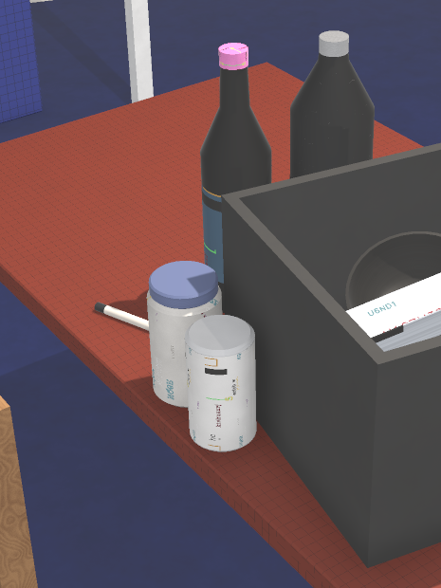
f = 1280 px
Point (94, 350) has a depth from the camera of 1.393 metres.
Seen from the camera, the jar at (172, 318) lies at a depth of 1.239 metres.
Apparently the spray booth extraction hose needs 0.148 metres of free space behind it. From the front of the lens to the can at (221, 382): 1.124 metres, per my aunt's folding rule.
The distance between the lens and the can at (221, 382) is 1.124 metres.
